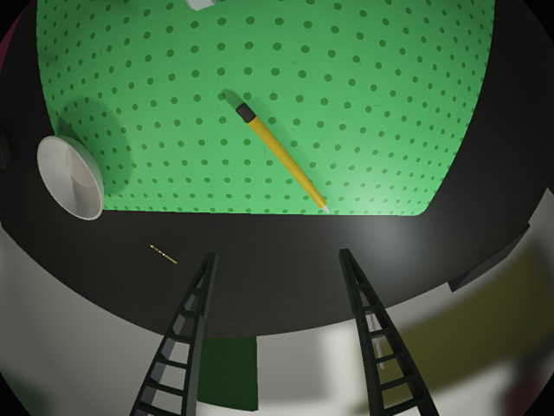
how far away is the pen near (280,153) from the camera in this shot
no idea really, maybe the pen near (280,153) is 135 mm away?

163 mm.

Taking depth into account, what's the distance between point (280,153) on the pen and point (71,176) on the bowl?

268 mm.

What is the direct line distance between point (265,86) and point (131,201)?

201 mm.

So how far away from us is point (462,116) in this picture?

137 mm.

